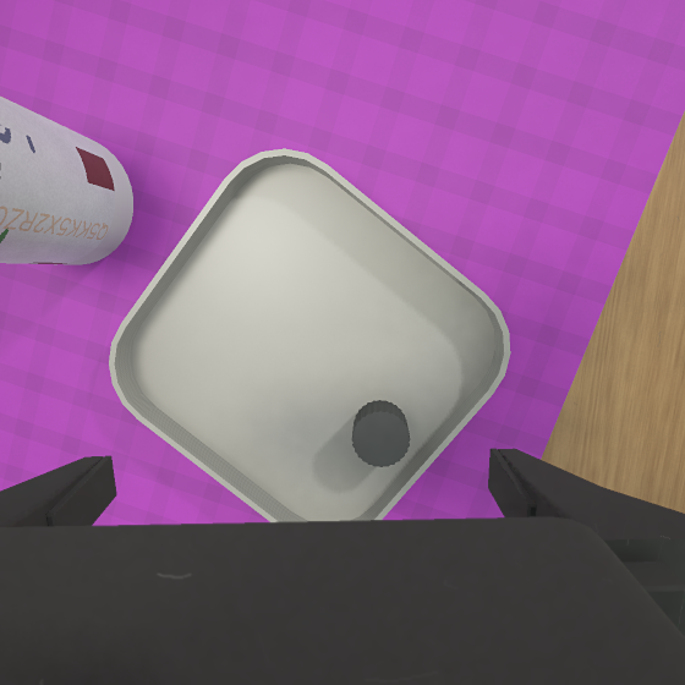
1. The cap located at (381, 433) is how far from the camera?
19 centimeters
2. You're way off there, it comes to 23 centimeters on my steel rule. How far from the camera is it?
23 centimeters
